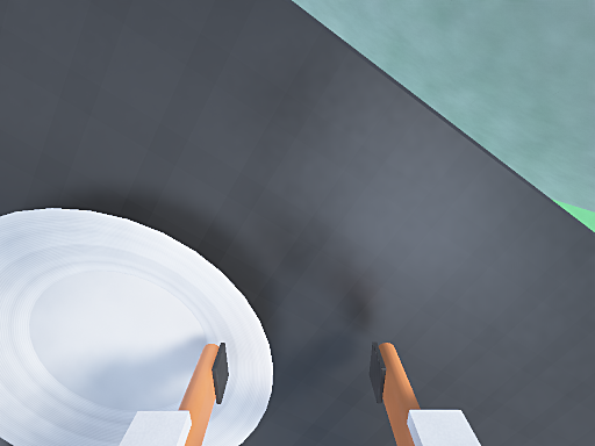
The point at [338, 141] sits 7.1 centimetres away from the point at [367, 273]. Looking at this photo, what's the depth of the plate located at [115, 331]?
16.1 centimetres.
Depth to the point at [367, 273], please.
15.3 centimetres.
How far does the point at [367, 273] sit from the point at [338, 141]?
7.1 centimetres.
